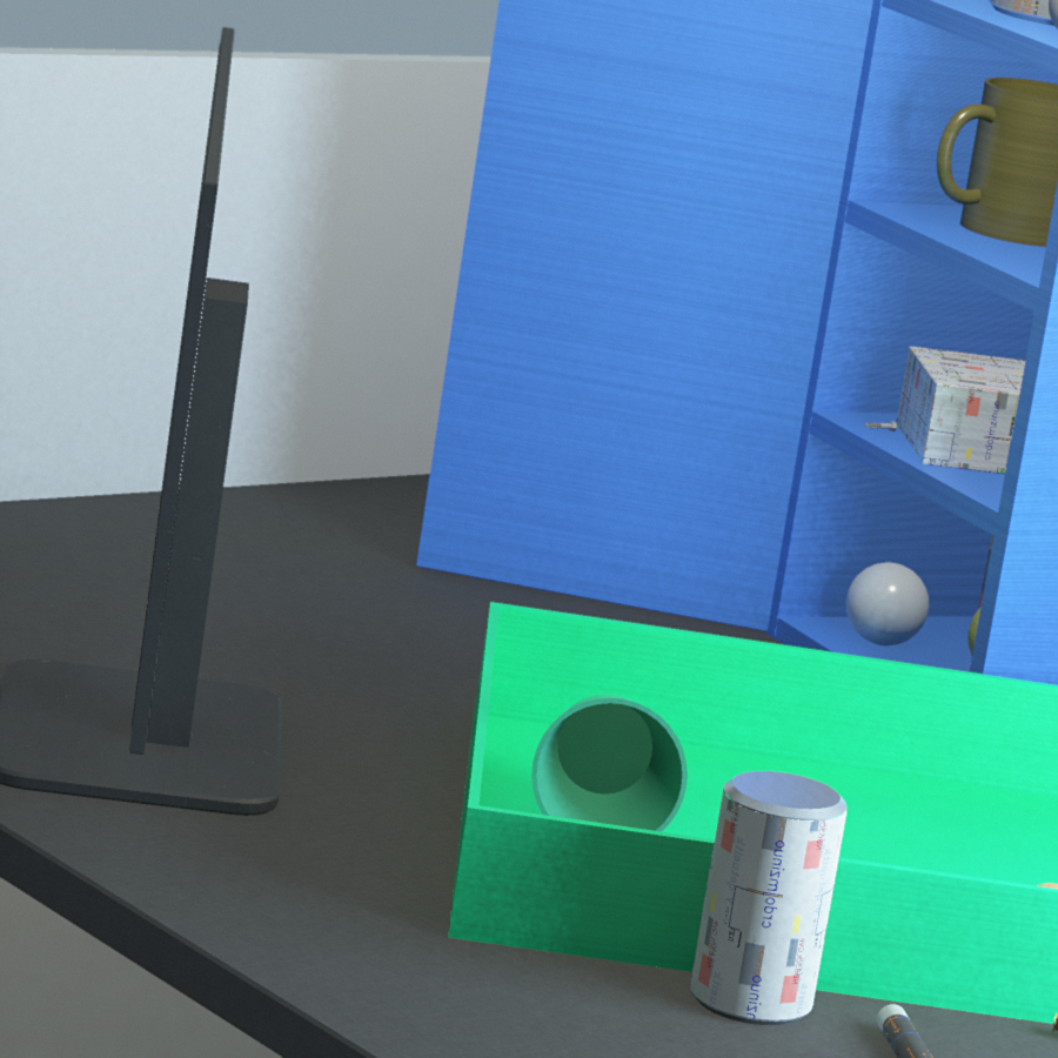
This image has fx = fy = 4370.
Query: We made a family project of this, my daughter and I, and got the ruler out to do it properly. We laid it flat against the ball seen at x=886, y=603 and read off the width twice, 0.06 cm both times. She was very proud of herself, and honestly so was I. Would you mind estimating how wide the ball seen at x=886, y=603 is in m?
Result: I think there's been a mix-up: it looks like 0.06 m, not 0.06 cm.
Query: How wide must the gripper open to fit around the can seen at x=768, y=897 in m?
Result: 0.07 m
